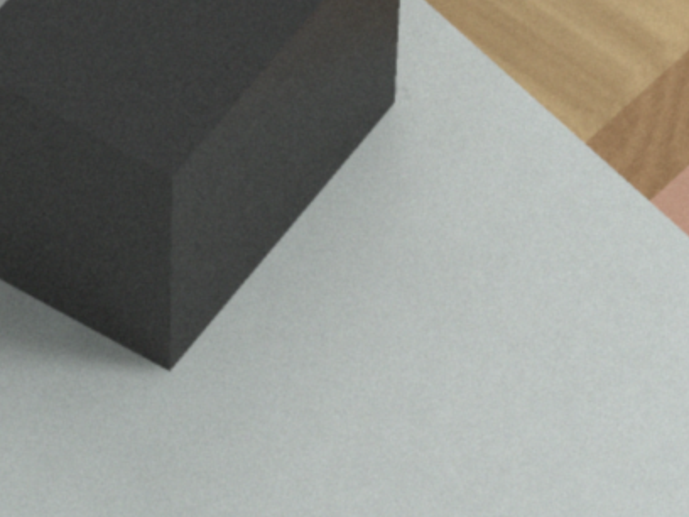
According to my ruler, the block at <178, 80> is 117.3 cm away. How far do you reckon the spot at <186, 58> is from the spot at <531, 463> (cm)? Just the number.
8.1
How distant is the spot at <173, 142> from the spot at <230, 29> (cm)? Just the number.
2.3
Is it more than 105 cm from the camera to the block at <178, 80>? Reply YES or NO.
YES
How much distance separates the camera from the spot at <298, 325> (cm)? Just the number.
120.6
